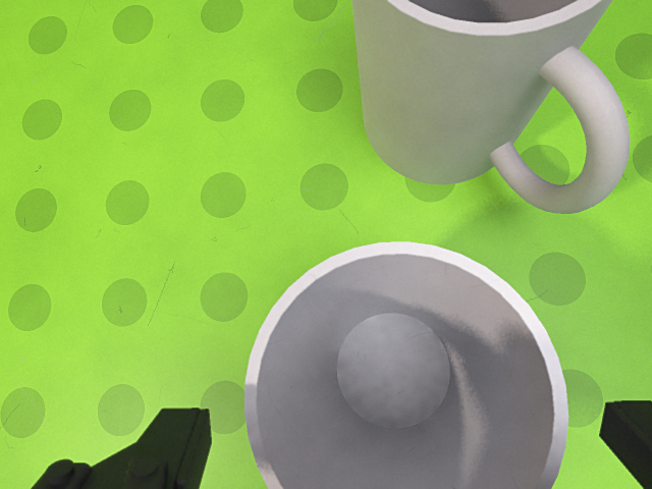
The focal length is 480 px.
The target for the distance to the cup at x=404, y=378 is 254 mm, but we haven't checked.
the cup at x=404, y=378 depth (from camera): 201 mm.
